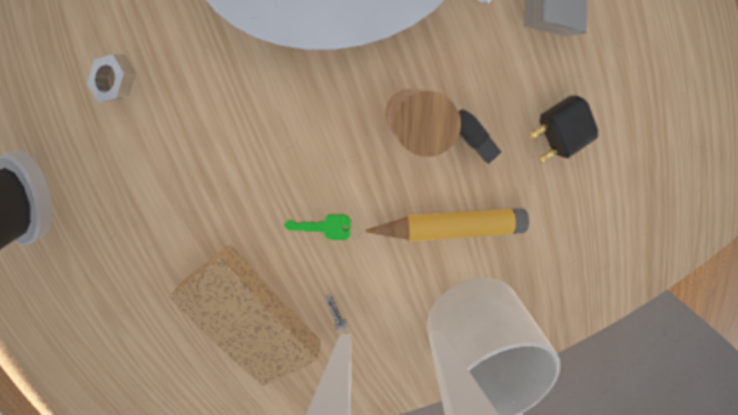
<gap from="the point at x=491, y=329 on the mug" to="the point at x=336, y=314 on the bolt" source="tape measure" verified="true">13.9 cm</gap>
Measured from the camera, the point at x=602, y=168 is 29.3 cm away.
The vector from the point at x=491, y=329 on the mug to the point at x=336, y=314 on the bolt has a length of 13.9 cm.
